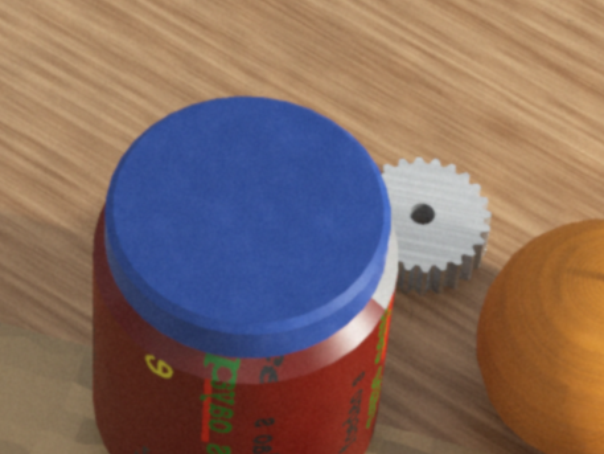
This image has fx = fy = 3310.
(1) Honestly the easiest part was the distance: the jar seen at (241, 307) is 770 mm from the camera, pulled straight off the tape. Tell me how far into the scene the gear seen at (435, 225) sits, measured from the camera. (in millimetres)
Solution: 884 mm
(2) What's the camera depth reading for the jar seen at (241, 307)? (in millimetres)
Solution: 770 mm
